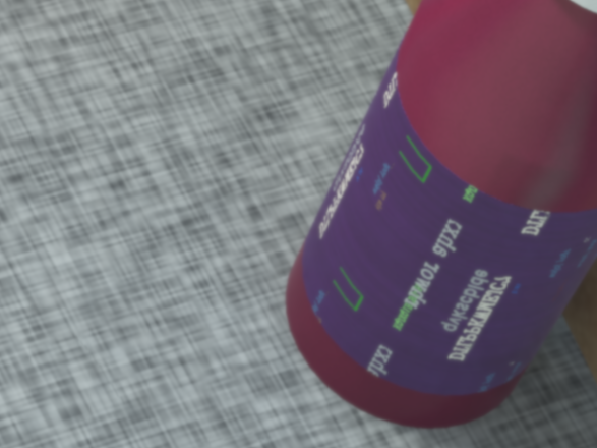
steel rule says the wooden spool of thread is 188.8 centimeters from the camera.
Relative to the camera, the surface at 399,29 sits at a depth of 79 centimeters.
